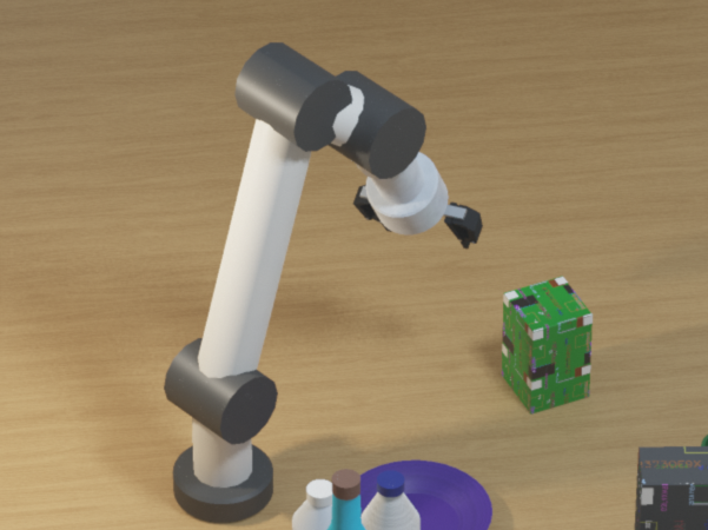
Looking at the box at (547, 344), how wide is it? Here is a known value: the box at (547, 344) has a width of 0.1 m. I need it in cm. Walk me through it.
True size = 10.0 cm (as stated)
So the width is 10.0 cm.
